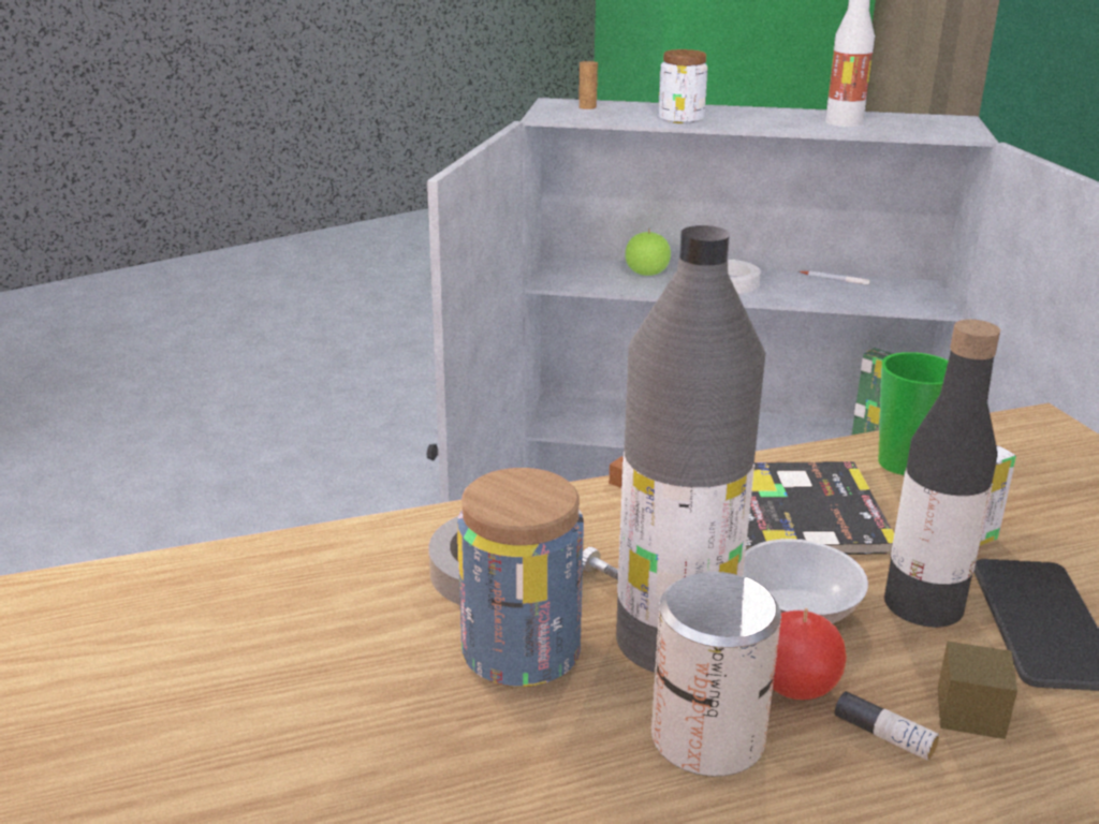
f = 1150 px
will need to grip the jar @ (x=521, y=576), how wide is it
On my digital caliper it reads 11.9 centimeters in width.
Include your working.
Actual size ≈ 11.9 cm (from the question)
No estimate is needed, so the answer is 11.9 cm.
